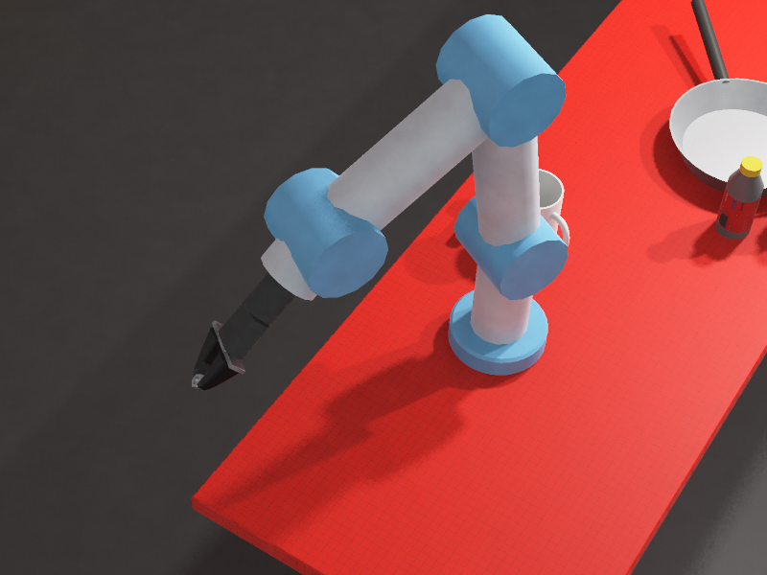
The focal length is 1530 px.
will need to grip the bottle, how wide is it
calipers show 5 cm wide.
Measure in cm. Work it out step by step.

True span = 5.0 cm (as stated)
So the width is 5.0 cm.
